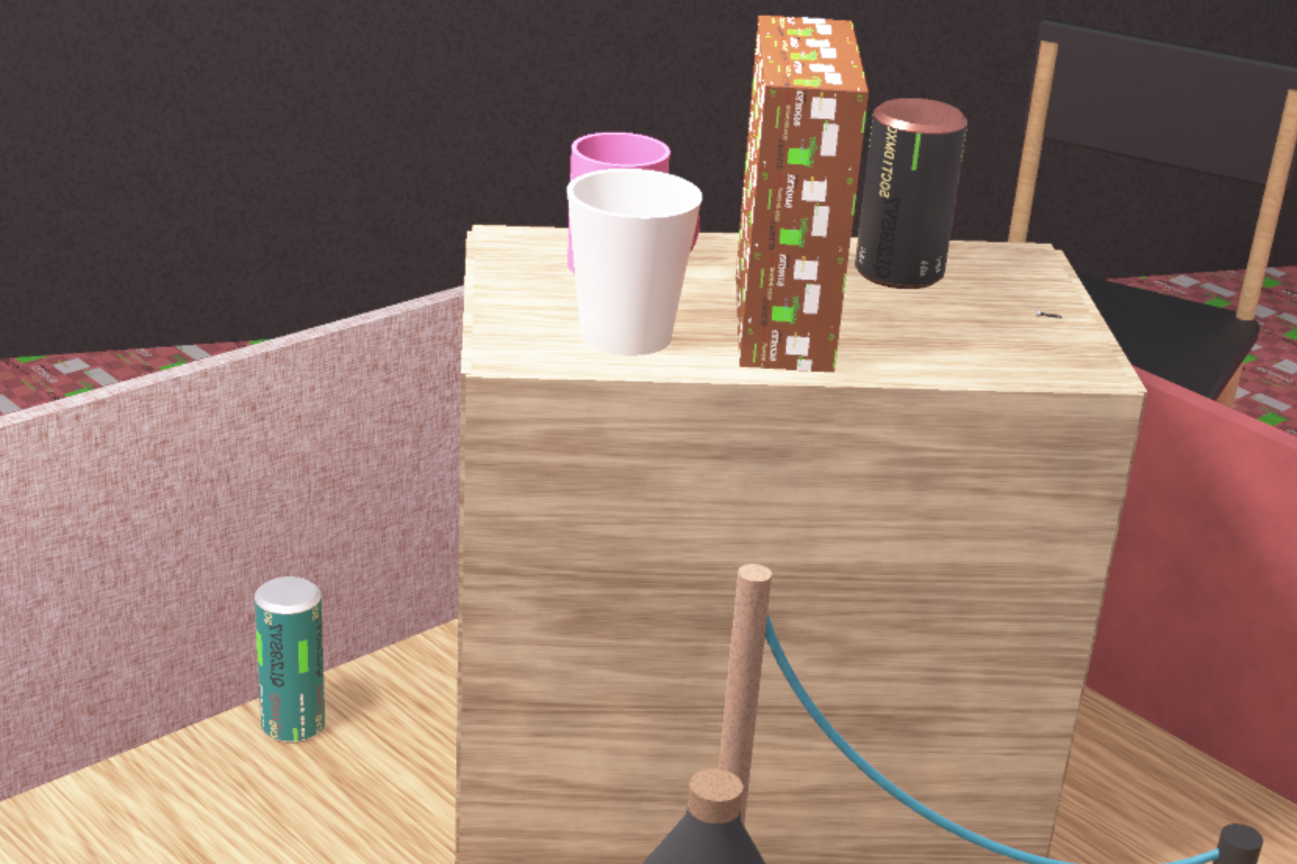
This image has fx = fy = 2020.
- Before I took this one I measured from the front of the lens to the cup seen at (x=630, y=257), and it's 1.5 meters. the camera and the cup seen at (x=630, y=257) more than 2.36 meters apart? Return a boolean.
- false
